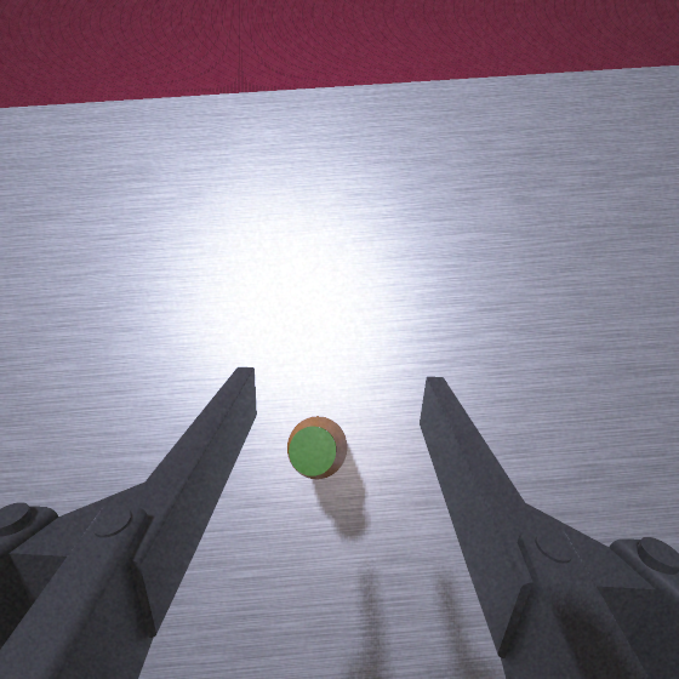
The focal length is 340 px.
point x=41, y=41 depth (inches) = 66
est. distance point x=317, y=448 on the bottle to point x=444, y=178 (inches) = 15.1
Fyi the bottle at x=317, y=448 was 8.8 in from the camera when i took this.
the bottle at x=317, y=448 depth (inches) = 8.8
